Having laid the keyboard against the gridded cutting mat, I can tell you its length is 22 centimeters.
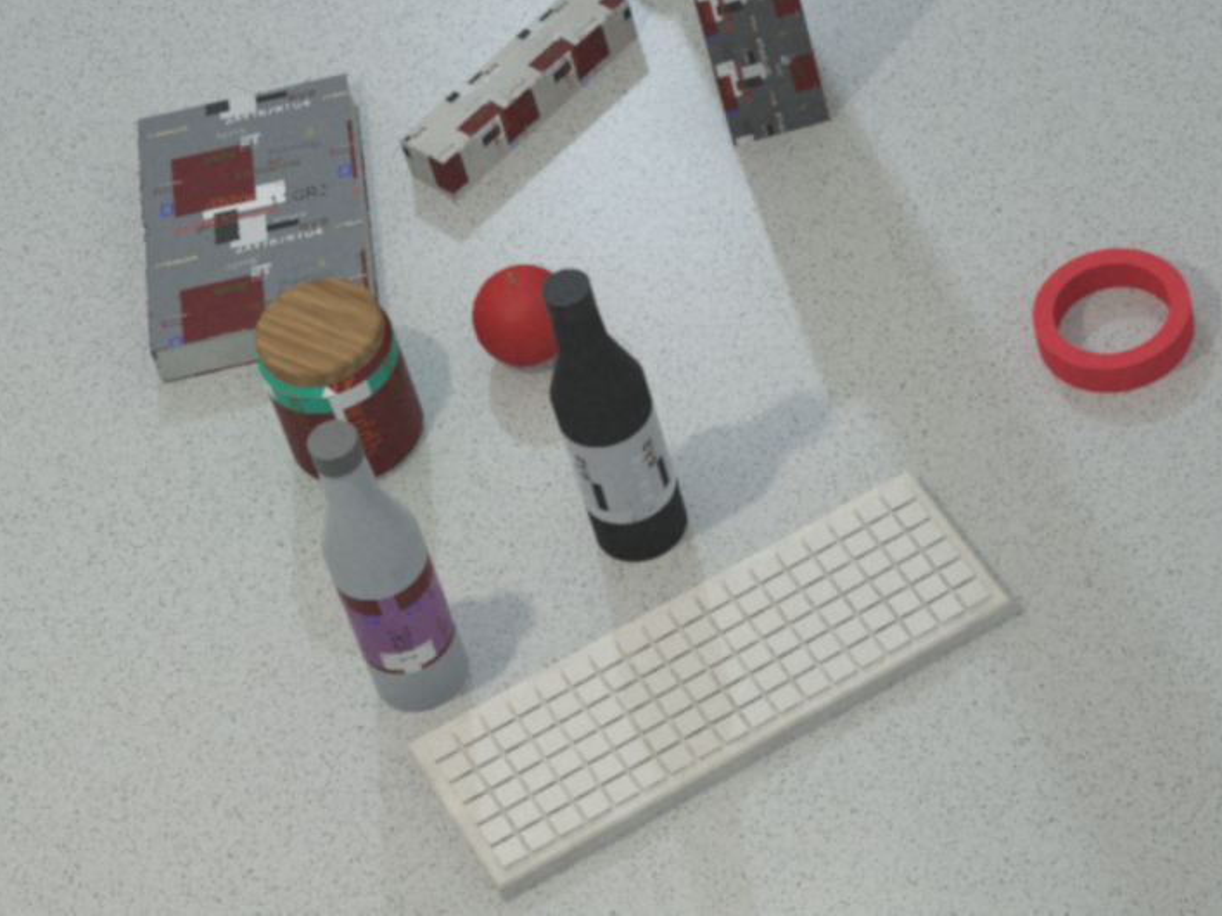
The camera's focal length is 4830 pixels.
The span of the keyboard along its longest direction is 22 centimeters.
